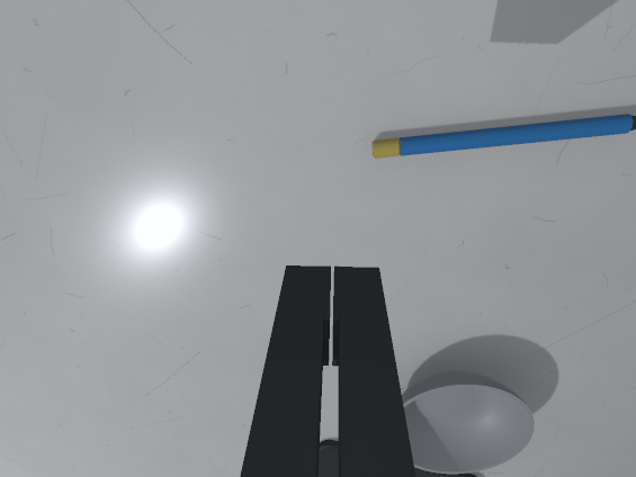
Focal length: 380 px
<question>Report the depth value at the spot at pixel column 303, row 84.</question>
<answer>About 0.199m</answer>
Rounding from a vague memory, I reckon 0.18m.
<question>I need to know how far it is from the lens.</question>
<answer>About 0.199m</answer>
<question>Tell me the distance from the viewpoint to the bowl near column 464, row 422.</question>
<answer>About 0.31m</answer>
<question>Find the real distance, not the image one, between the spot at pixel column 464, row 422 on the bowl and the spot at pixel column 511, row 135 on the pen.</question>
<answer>About 0.236m</answer>
